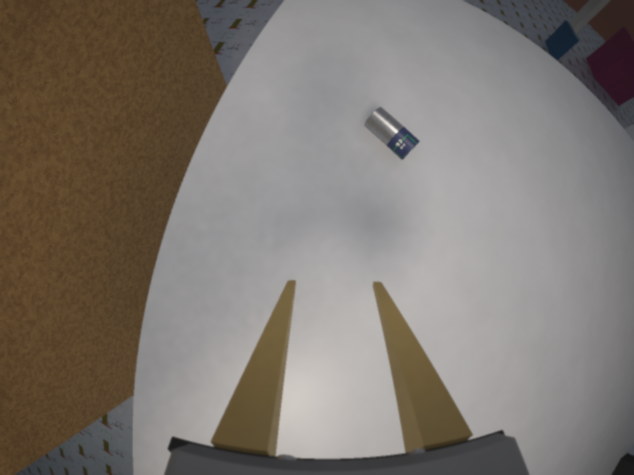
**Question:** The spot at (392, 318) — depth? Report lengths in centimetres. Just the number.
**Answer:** 12.4

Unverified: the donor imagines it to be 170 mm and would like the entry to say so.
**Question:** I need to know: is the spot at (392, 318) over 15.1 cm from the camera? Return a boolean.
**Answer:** false

